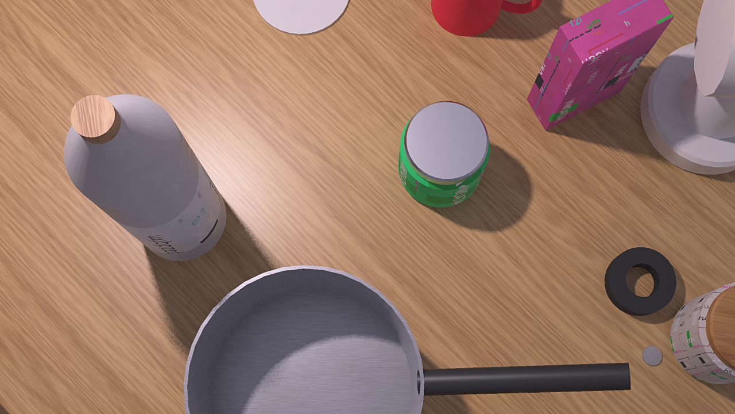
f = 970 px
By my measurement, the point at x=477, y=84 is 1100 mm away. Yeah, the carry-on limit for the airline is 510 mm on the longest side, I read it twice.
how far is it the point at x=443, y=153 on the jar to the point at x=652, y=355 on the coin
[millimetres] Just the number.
314
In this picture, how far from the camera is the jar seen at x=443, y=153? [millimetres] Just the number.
972
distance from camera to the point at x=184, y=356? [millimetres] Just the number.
1032
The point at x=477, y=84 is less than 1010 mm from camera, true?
no
